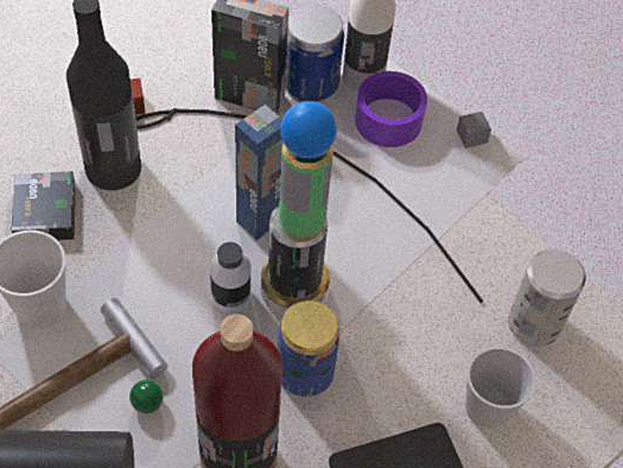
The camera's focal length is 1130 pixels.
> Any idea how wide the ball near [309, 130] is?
0.054 m
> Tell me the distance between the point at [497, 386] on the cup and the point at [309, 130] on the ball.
0.422 m
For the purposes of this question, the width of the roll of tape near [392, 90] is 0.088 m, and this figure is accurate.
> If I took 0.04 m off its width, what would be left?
0.048 m
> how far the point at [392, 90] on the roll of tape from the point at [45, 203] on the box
0.482 m
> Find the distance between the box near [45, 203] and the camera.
1.4 m
